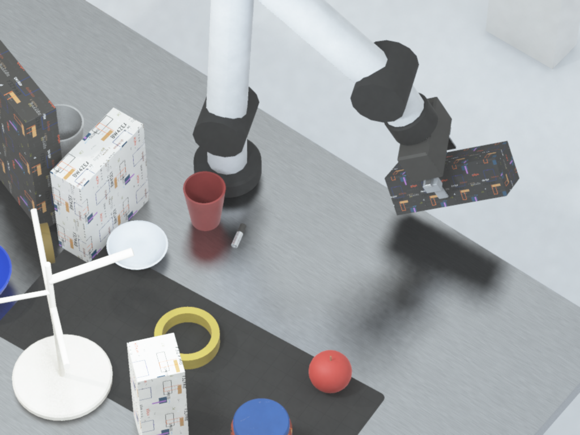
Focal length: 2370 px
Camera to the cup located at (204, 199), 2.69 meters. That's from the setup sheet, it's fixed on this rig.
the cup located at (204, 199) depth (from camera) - 2.69 meters.
